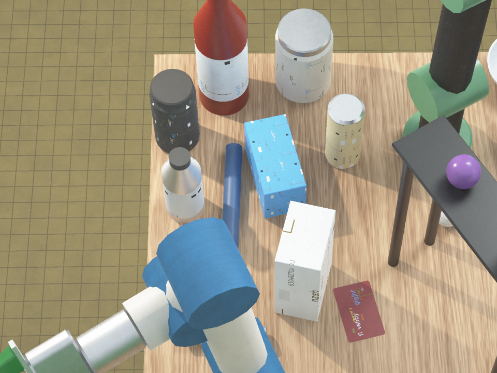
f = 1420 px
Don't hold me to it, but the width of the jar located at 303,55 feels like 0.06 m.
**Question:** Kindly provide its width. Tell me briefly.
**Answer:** Around 0.08 m across.

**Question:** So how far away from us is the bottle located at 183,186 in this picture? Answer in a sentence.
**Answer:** The camera is 1.98 m from the bottle located at 183,186.

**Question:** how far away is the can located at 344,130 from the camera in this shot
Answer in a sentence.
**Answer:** It's roughly 2.03 m from the lens.

